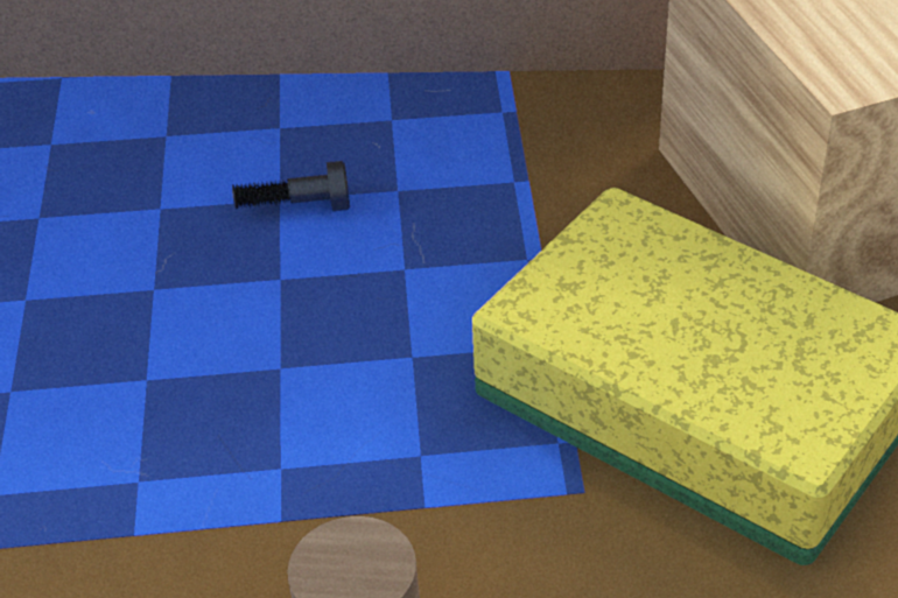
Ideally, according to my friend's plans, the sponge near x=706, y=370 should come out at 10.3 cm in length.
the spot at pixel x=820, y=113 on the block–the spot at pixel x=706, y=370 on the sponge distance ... 7.2 cm.
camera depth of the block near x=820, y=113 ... 38.9 cm.
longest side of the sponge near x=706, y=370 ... 10.8 cm.
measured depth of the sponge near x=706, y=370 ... 38.4 cm.
